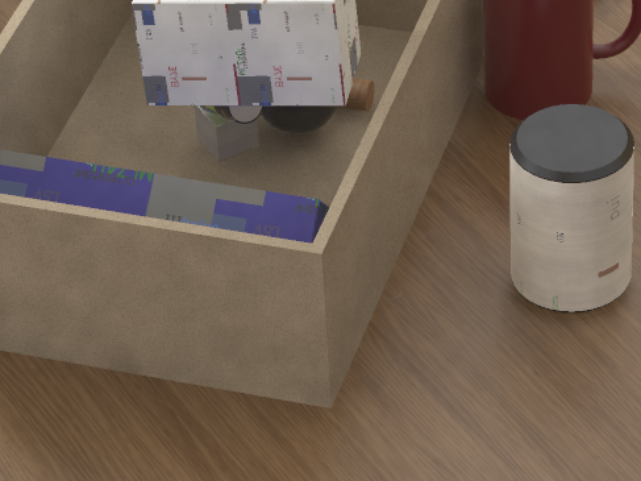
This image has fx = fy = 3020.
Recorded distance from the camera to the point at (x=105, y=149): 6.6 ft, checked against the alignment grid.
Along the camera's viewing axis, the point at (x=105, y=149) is 6.6 ft out.
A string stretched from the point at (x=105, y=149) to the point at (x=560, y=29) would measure 1 ft.
